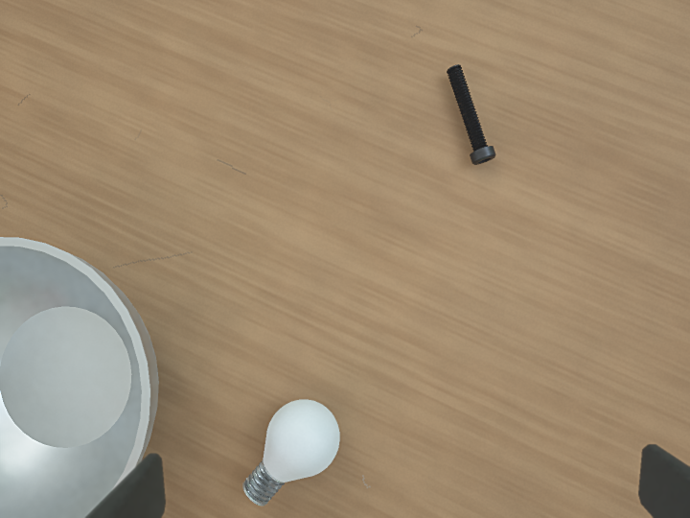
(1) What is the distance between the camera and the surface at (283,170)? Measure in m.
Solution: 0.199 m
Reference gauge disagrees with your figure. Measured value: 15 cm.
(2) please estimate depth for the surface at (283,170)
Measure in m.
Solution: 0.15 m
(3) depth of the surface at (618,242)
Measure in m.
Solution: 0.14 m
